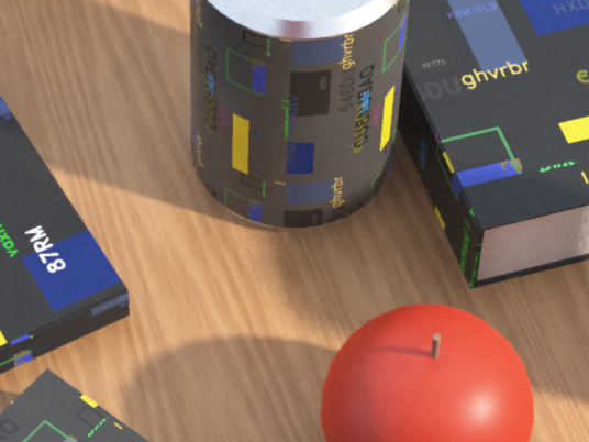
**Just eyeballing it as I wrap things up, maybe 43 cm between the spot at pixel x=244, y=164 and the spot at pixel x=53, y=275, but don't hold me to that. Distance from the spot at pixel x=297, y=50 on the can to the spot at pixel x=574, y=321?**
My estimate is 14.5 cm.

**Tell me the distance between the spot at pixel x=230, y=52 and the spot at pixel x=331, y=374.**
It comes to 11.1 cm.

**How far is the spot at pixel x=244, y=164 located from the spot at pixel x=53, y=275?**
Just about 7.6 cm.

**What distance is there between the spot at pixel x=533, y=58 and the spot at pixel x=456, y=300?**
I'd say 9.4 cm.

